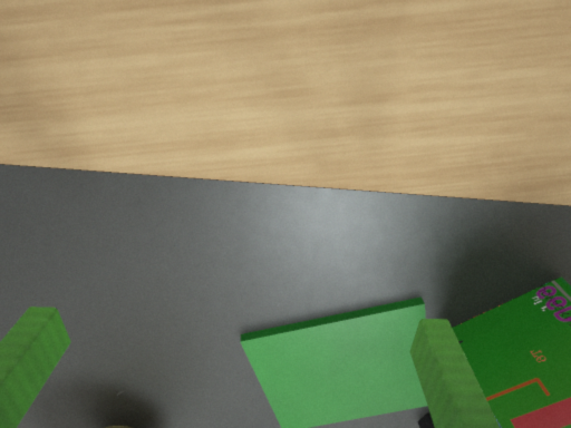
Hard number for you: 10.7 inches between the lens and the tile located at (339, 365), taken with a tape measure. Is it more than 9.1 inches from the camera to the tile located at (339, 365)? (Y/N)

Y

